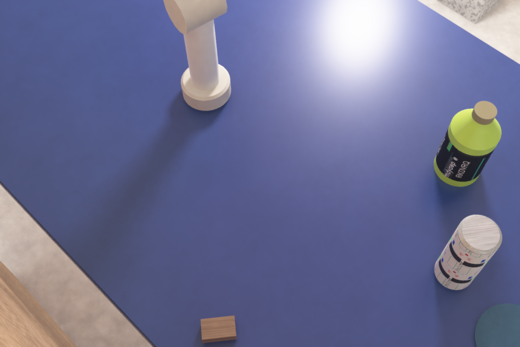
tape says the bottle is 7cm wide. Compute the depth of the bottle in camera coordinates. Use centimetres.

The camera is 90cm from the bottle.

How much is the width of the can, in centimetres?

5cm wide.

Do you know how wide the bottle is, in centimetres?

It's 7cm.

